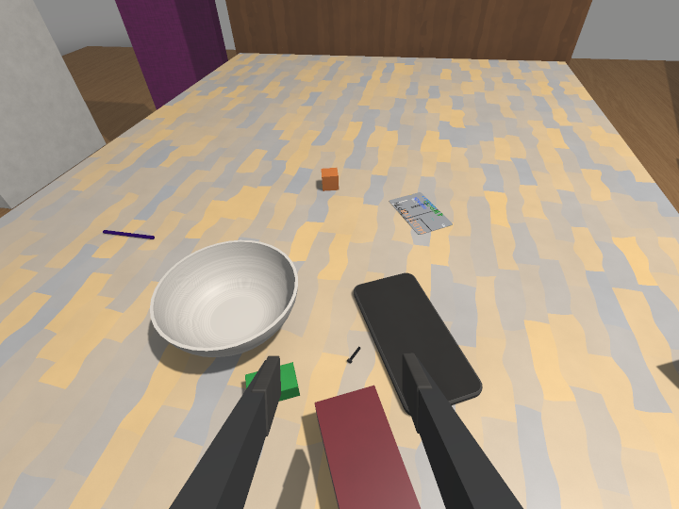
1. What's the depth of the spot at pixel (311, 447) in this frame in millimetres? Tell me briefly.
Maybe 291 mm.
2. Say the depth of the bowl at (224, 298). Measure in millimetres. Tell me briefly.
About 403 mm from the camera.
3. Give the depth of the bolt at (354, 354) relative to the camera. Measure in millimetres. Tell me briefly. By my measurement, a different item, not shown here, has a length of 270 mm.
Roughly 347 mm from the viewpoint.
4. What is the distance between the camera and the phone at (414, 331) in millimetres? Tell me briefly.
359 mm, roughly.
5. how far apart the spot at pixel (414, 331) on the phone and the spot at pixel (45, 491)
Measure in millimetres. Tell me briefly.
Approximately 326 mm.
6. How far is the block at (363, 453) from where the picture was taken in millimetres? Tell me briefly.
255 mm or so.
